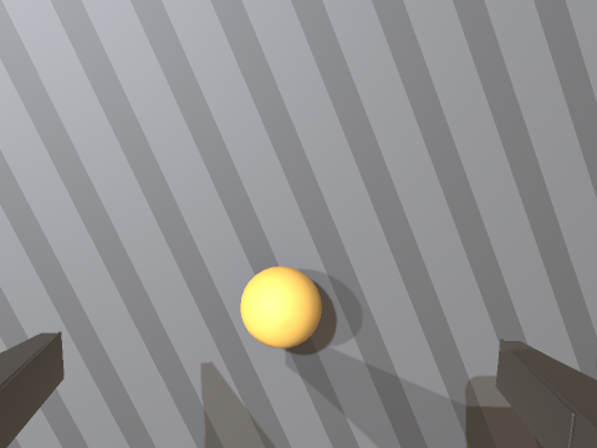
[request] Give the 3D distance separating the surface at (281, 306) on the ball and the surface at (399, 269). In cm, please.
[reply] 5
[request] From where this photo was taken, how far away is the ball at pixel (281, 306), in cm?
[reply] 17.4
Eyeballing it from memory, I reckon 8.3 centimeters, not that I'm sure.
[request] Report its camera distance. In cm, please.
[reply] 17.4
